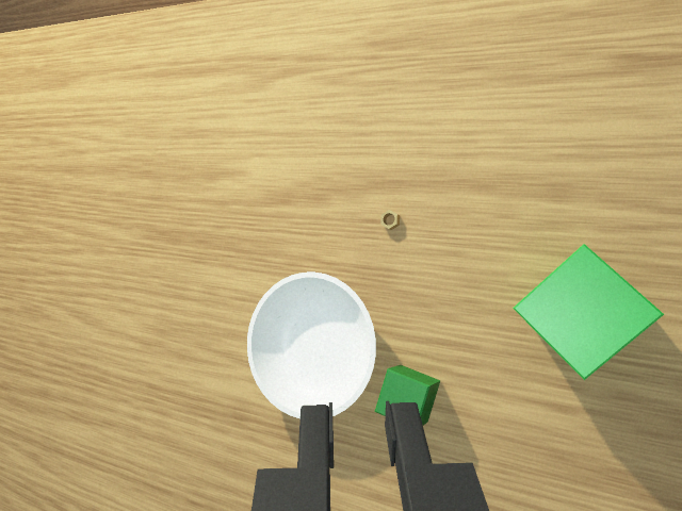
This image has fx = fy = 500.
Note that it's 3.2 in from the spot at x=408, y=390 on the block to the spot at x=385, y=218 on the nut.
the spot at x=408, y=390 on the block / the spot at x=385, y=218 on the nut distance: 3.2 in
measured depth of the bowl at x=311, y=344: 9.9 in
